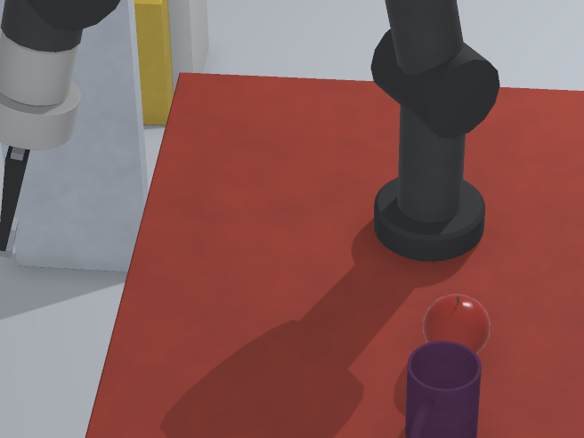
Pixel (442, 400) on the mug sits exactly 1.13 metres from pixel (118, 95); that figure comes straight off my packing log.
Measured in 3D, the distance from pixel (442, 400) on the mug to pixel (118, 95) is 1.13 metres.
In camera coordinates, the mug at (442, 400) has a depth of 1.7 metres.
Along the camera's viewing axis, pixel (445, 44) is 1.82 metres out.
